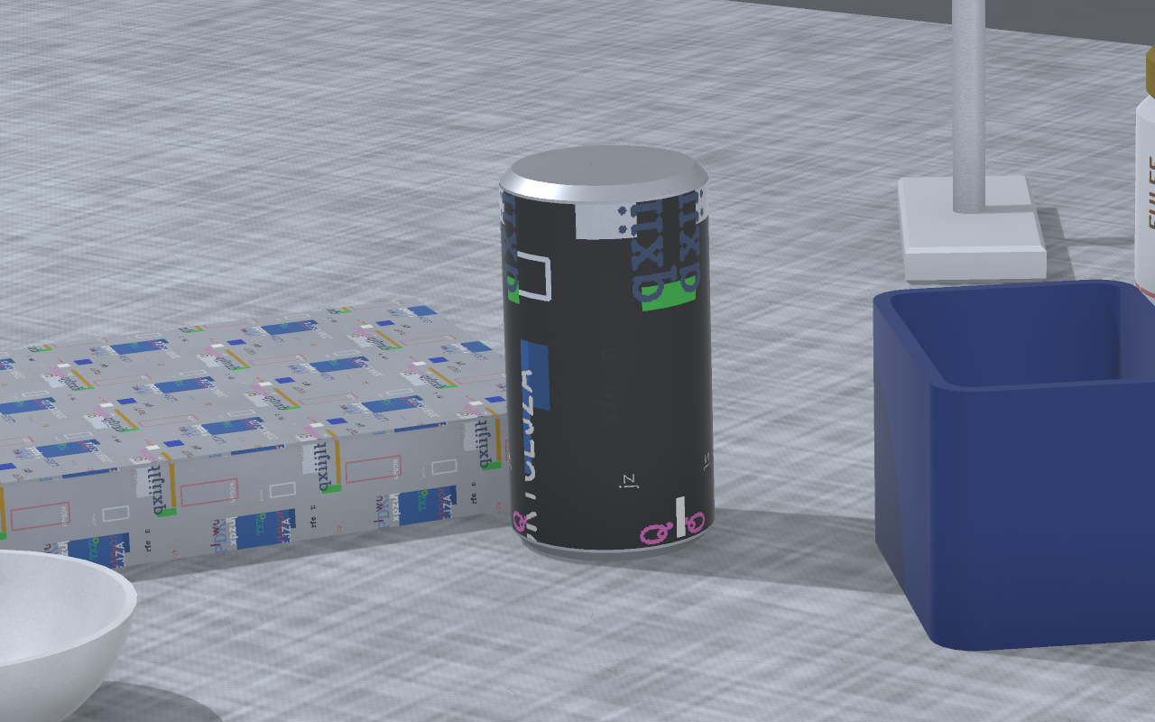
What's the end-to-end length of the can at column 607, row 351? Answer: 133 millimetres
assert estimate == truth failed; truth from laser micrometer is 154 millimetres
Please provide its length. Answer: 154 millimetres
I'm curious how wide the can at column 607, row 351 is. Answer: 75 millimetres
